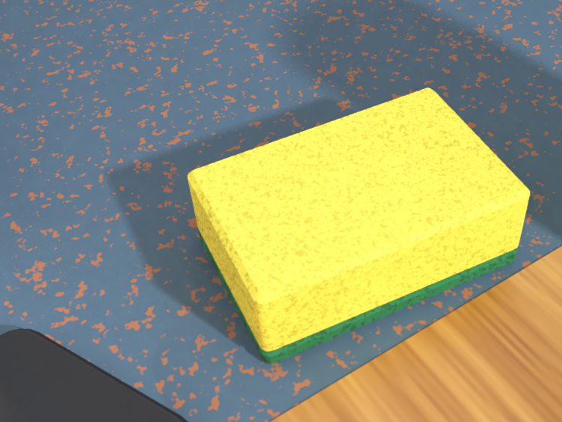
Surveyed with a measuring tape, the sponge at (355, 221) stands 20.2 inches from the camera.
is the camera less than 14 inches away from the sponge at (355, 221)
No.
